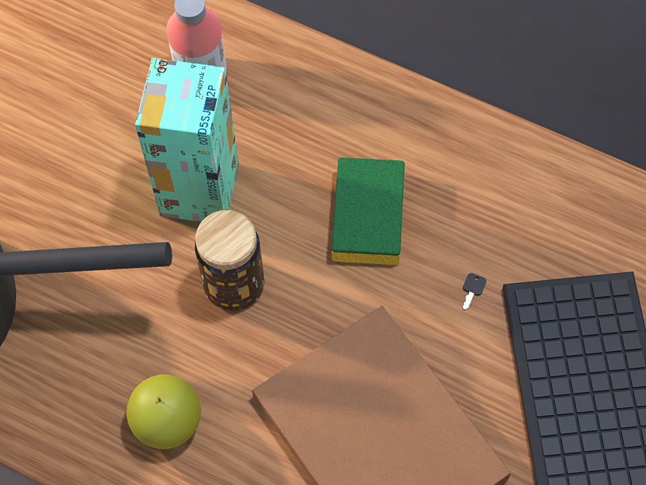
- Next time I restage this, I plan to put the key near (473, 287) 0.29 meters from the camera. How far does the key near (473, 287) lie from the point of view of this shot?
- 1.35 meters
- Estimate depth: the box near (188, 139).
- 1.24 meters
